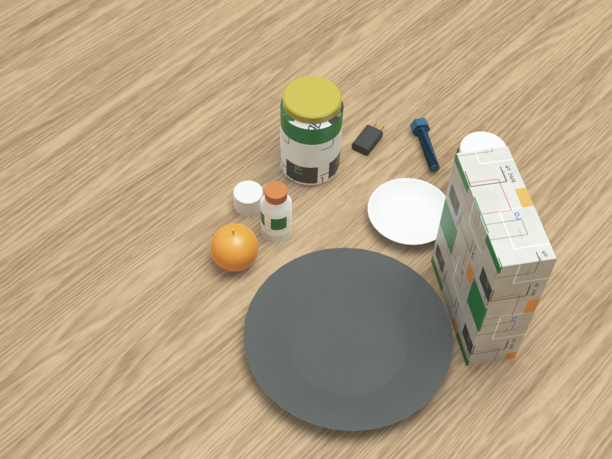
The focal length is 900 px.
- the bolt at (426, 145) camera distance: 133.4 cm
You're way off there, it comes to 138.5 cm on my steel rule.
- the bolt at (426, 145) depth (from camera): 138.5 cm
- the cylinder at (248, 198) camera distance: 129.9 cm
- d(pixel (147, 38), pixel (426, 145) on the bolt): 52.6 cm
